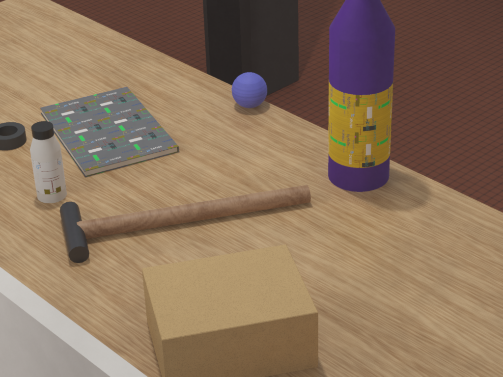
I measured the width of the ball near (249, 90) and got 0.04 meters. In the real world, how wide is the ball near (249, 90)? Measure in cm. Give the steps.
True size: about 4.0 cm, as given
No estimate is needed, so the answer is 4.0 cm.
